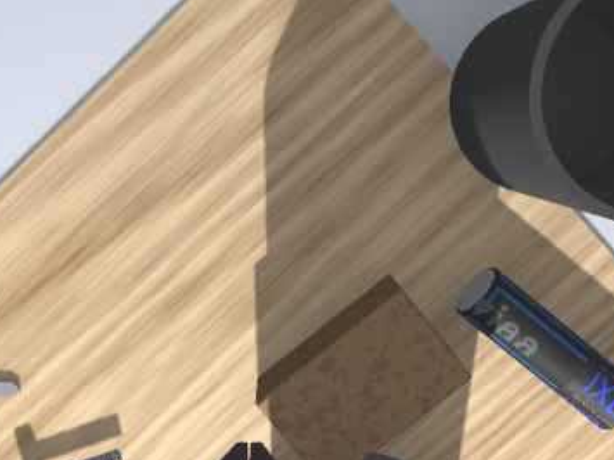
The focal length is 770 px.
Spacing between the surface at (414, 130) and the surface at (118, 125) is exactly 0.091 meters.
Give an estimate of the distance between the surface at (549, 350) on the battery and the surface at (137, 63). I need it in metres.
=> 0.151 meters
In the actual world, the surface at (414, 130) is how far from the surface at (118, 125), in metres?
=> 0.091 meters
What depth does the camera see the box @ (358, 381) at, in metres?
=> 0.224 meters
